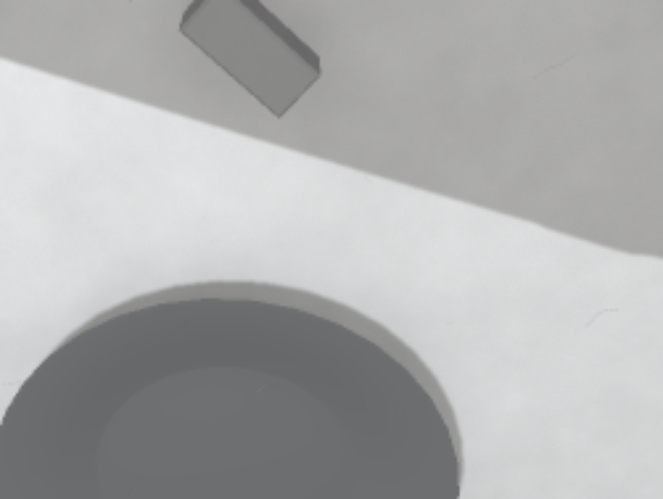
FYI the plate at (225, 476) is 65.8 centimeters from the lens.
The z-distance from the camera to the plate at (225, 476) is 65.8 centimeters.
